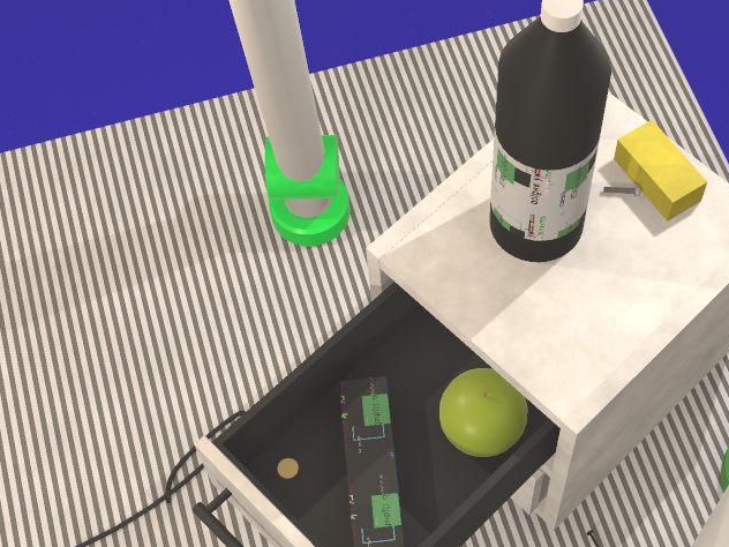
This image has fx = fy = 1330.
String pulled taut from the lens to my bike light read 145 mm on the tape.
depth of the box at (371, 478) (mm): 1208
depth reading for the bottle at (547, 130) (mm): 1028
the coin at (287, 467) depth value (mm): 1259
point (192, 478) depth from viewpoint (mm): 1413
